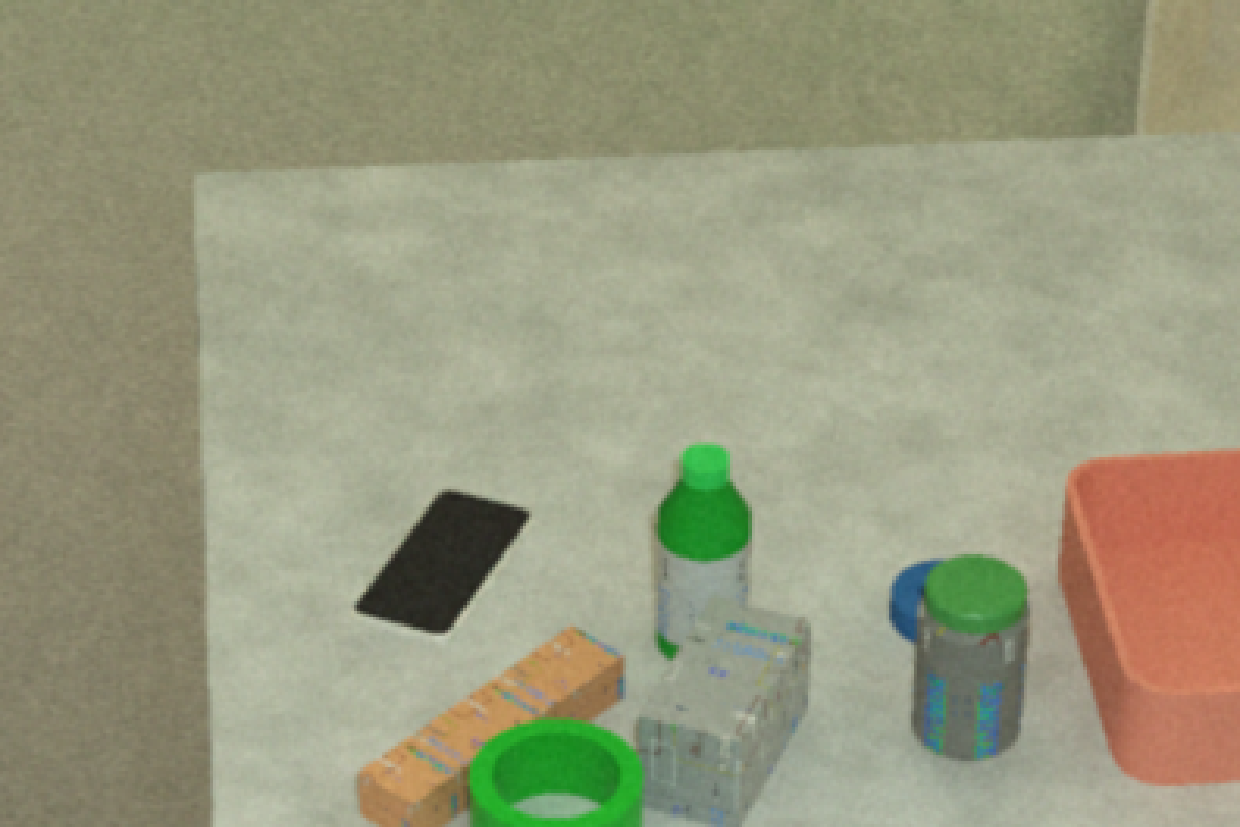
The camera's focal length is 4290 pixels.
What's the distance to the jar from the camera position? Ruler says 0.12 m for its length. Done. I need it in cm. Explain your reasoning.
True size = 12.0 cm (given)
Opposite edges: (964, 760), (978, 557)
Size in the image = √((978 - 964)² + (760 - 557)²) = 203 px
Depth = focal length · true size / size in the image = 4290 · 12.0 / 203 = 253.6 cm
